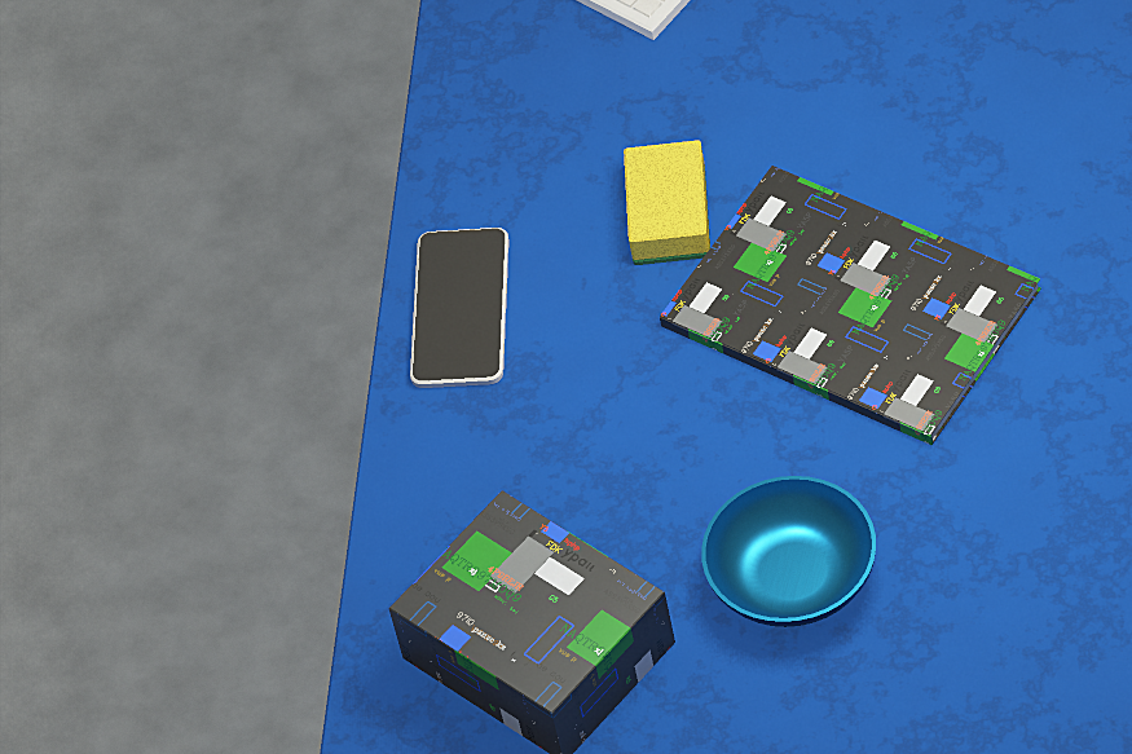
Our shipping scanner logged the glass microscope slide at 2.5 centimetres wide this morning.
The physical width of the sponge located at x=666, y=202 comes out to 6 centimetres.
